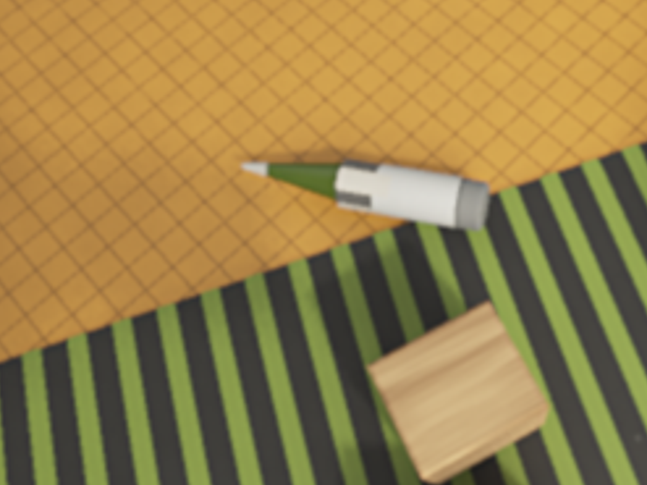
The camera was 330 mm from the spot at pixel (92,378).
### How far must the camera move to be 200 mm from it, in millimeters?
130 mm

